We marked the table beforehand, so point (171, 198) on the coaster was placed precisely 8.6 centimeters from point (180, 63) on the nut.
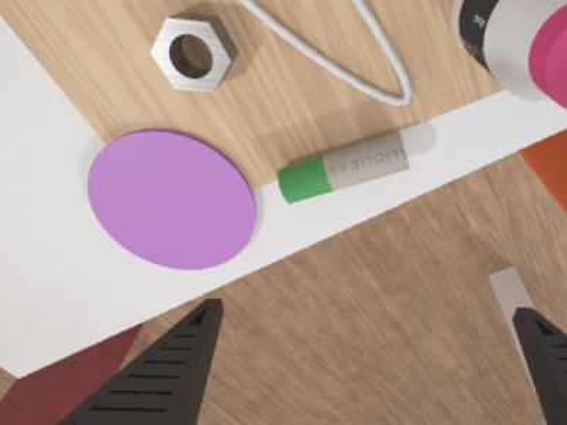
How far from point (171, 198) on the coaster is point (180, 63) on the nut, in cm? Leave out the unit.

8.6

